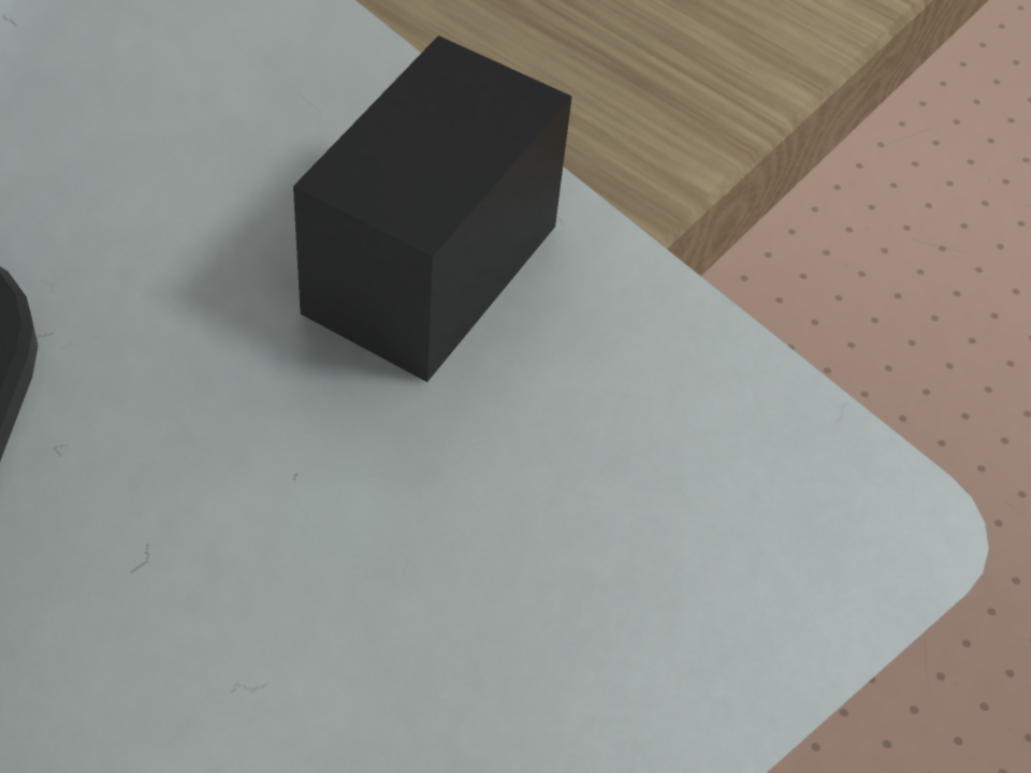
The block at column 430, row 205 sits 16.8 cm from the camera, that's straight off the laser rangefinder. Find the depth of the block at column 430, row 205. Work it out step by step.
Distance ≈ 16.8 cm (as stated)
Answer: 16.8 cm
